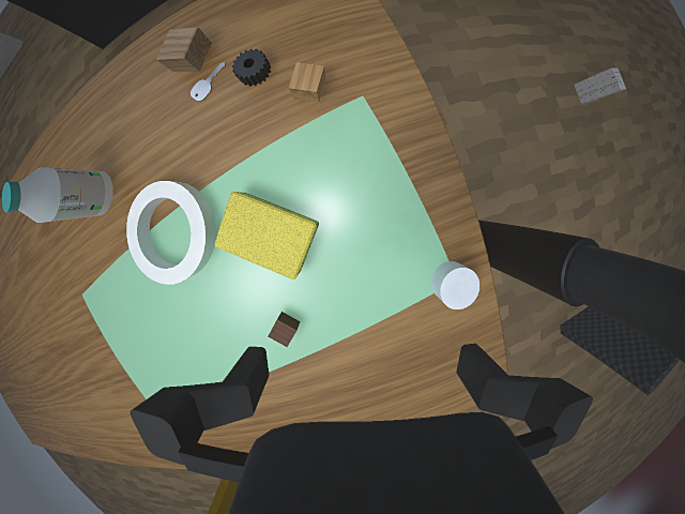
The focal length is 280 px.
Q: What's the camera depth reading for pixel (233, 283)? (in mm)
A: 288 millimeters
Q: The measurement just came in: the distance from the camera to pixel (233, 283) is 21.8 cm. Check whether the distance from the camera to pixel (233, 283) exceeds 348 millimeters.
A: no
